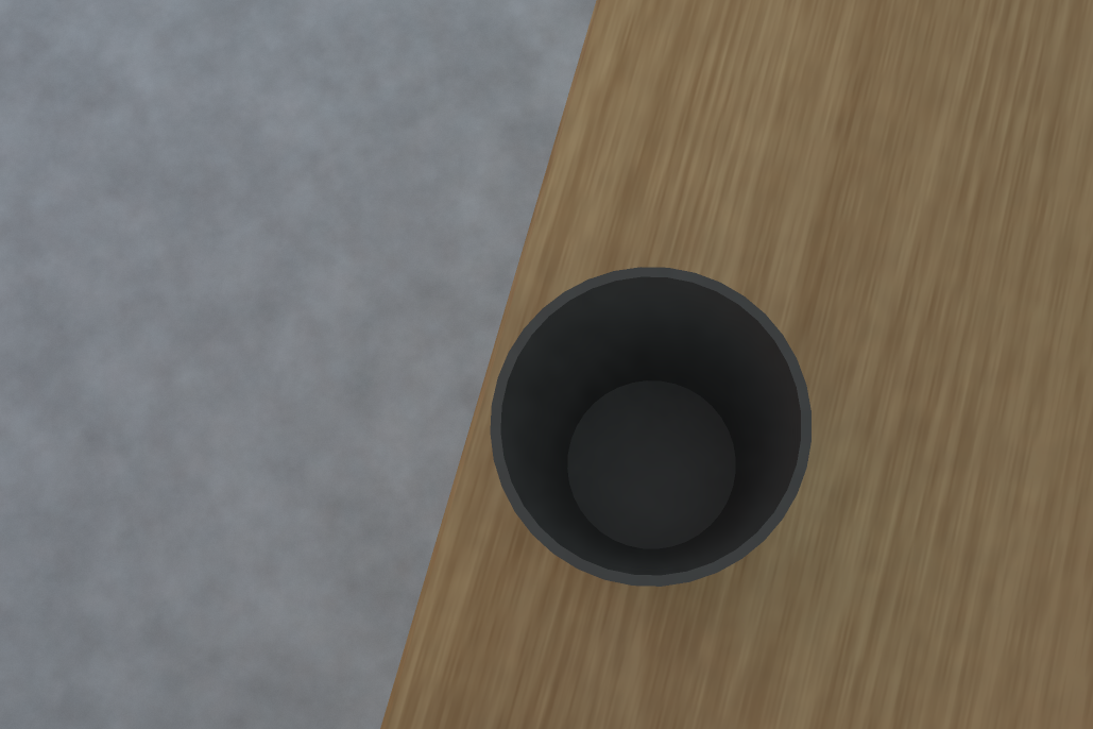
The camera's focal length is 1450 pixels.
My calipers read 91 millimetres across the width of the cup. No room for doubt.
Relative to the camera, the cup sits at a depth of 503 millimetres.
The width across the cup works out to 91 millimetres.
